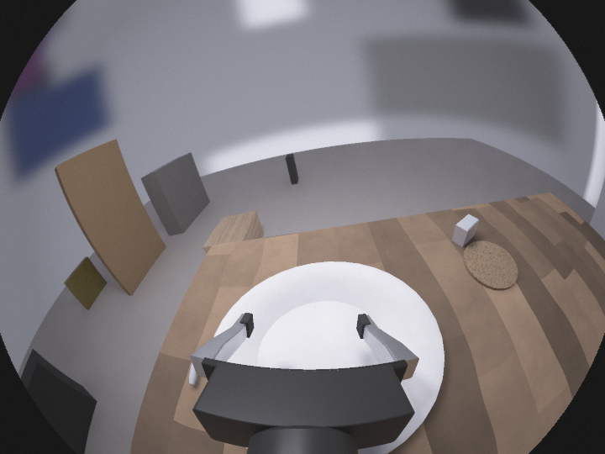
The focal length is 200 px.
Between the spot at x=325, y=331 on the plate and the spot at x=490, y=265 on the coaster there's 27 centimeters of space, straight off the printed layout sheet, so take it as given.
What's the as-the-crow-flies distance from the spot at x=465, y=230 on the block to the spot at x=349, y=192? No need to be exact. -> 225 centimeters
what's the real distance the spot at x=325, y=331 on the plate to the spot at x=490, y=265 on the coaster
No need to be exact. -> 27 centimeters
